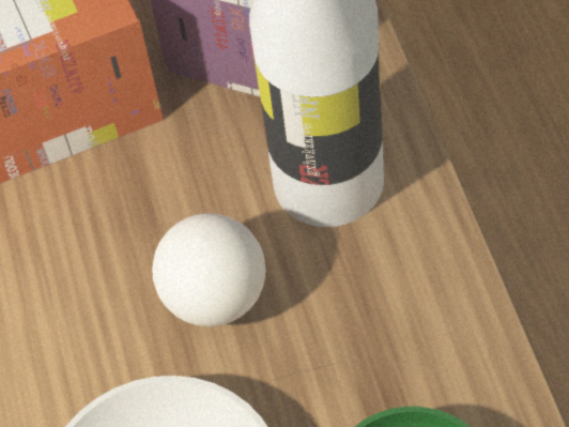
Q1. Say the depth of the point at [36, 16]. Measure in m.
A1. Around 0.793 metres.

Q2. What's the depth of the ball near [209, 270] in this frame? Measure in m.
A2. Somewhere near 0.744 metres.

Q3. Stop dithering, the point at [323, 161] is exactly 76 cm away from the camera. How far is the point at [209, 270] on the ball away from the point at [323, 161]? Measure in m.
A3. It comes to 0.079 metres.

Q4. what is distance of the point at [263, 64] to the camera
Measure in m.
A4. 0.715 metres.

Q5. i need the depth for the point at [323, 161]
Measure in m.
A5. It's 0.76 metres away.

